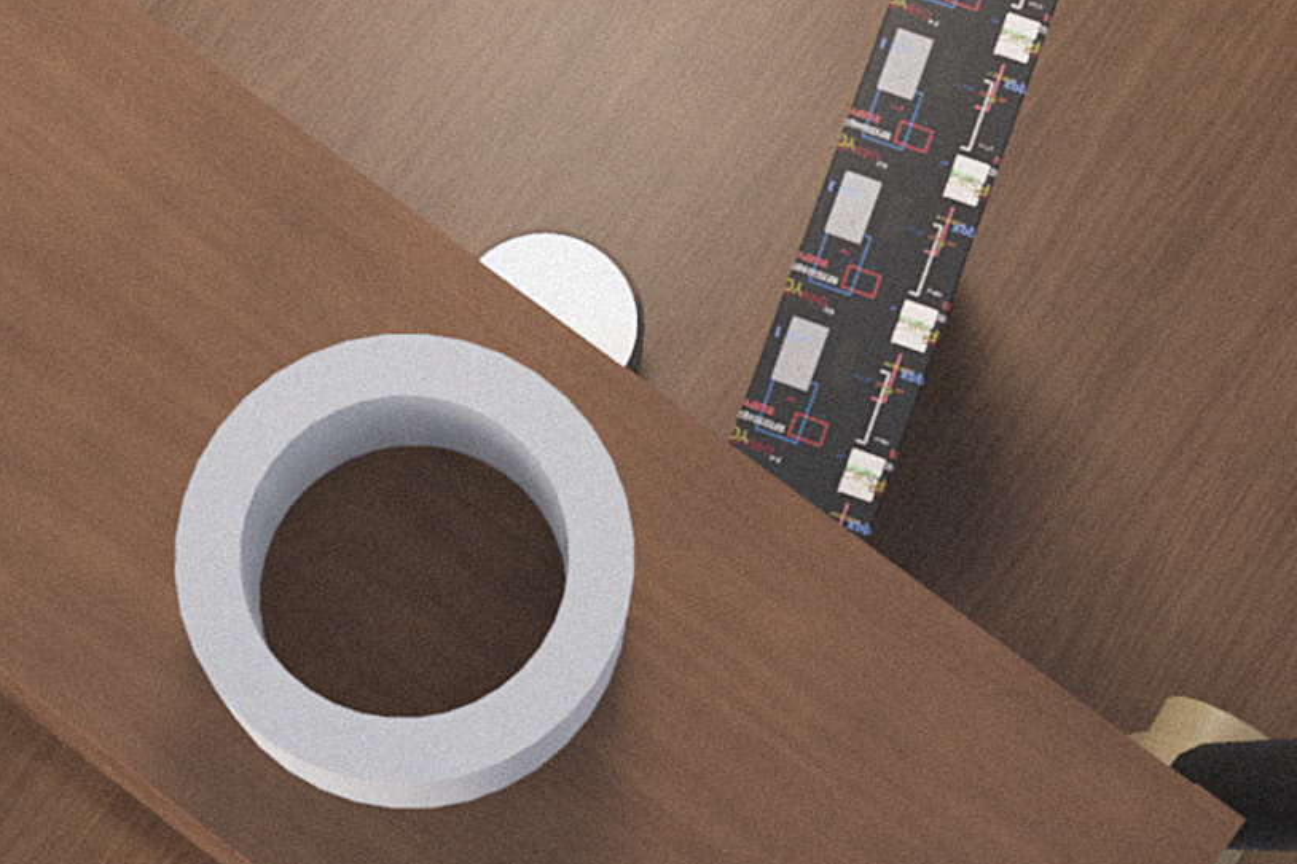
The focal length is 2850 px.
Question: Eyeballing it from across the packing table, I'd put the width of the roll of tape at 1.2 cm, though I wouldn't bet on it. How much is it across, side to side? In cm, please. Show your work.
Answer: Depth: about 65.3 cm
Endpoints: (176, 571), (631, 571)
Span in the image = 631 - 176 = 455 px
Physical span = depth * span in the image / focal length = 65.3 * 455 / 2850 = 10.4 cm
